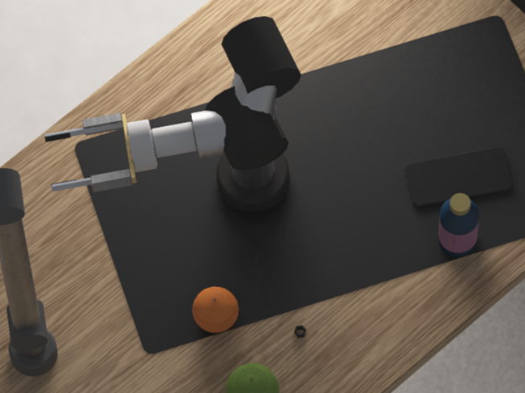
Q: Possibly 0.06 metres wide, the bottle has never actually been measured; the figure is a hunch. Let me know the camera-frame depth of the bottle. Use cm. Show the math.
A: Real span: about 5.6 cm
Edges: (439, 224), (477, 226)
Span in pixels = sqrt((477 - 439)^2 + (226 - 224)^2) = 38 px
Focal length: about 3280 px
Depth = focal length * real span / span in pixels = 3280 * 5.6 / 38 = 483.4 cm
